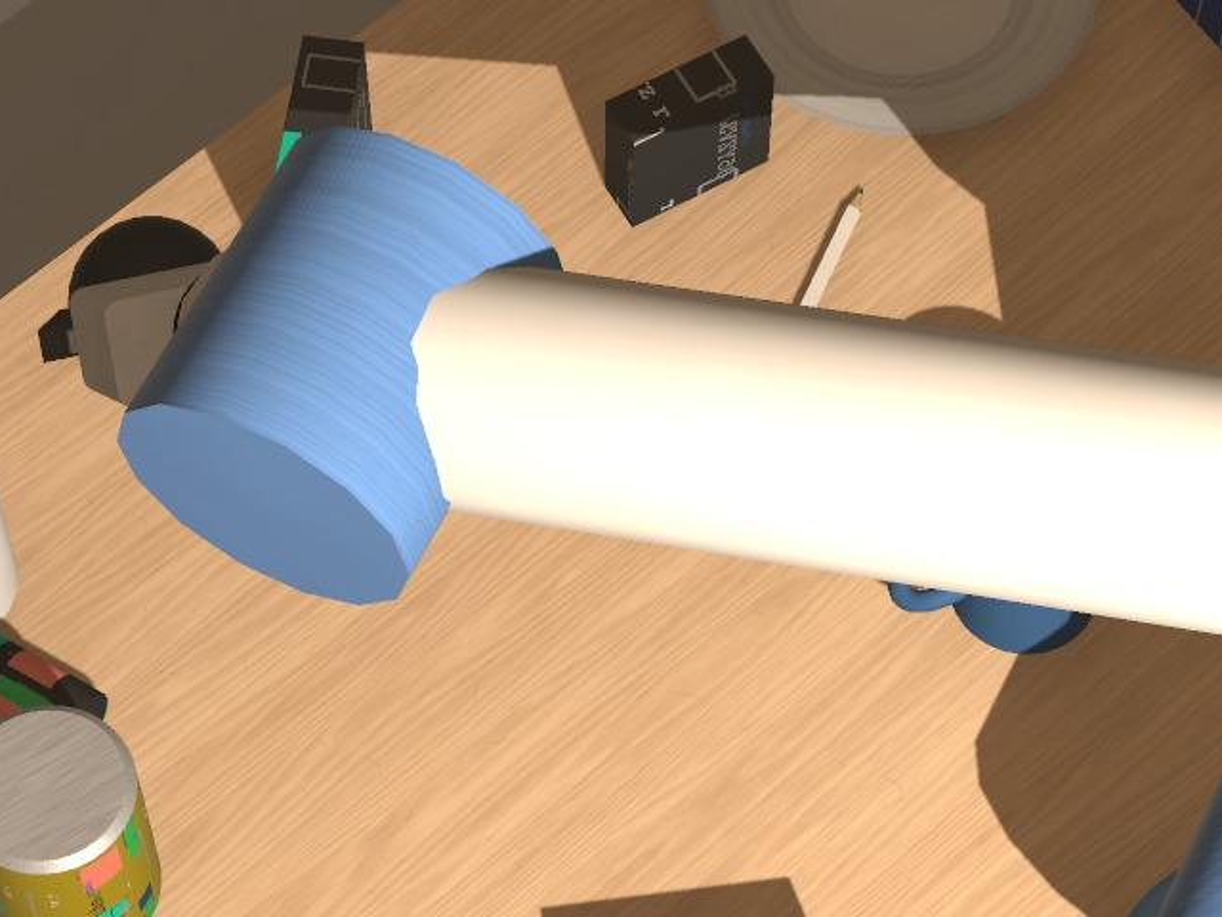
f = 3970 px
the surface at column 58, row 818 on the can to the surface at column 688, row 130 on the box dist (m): 0.44
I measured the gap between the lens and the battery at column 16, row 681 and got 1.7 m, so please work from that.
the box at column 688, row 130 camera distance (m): 1.8
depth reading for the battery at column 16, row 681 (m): 1.7
